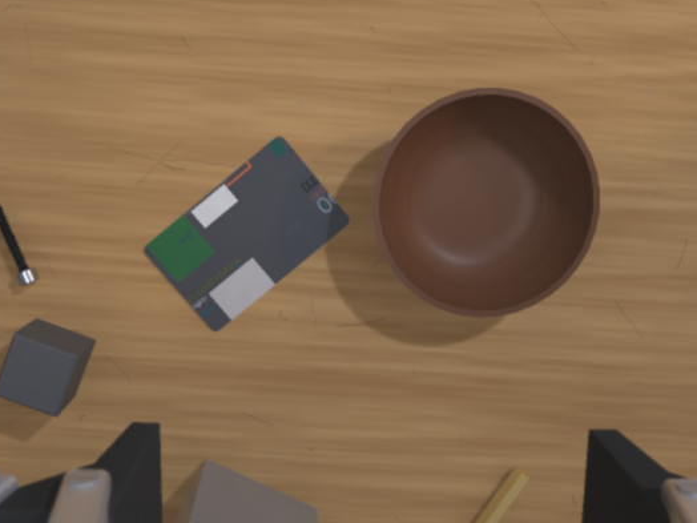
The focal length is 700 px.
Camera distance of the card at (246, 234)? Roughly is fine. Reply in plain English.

That's 33cm.

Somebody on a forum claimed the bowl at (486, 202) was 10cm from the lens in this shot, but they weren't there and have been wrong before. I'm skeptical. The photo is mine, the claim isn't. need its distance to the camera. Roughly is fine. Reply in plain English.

34cm, roughly.

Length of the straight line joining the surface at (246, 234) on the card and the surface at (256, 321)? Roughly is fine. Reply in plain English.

approx 4cm

